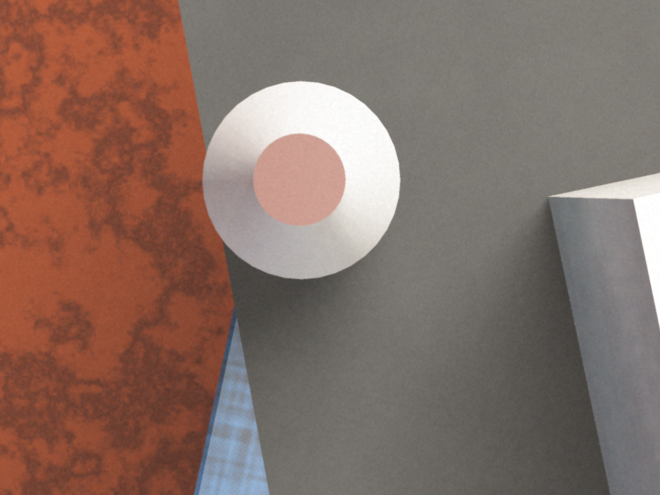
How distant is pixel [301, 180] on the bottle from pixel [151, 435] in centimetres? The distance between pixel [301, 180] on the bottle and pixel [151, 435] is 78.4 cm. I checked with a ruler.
78.4 cm
